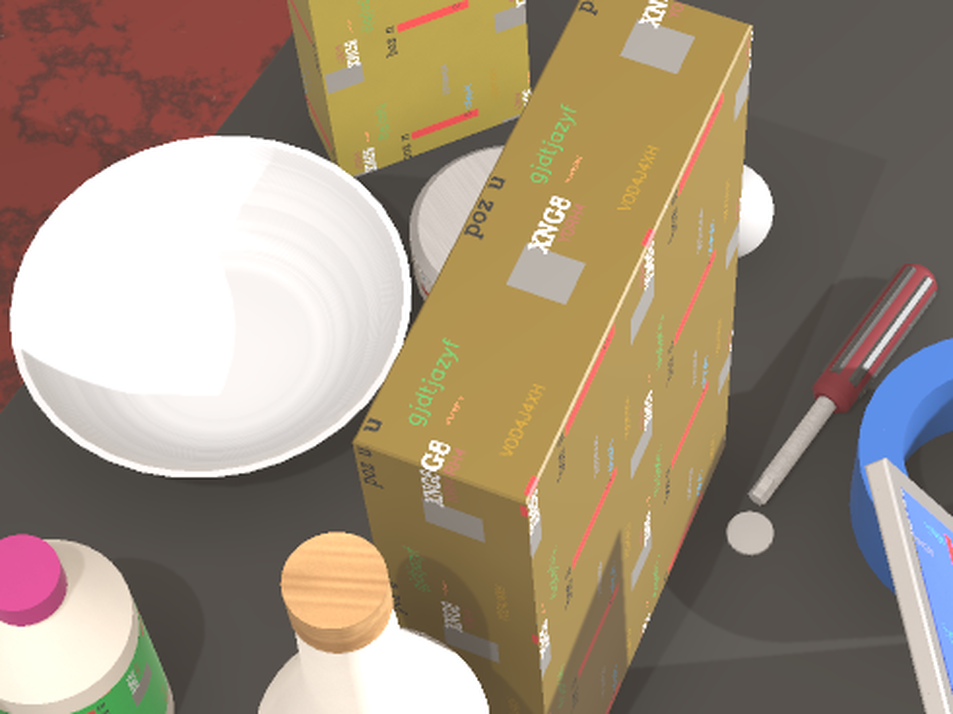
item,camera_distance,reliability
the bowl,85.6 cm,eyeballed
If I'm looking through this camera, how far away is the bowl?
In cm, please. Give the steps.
True size ~ 16.6 cm
Endpoints: (12, 306), (408, 306)
Size in the image = 408 - 12 = 396 px
Focal length ~ 2520 px
Depth = focal length * true size / size in the image = 2520 * 16.6 / 396 = 105.6 cm
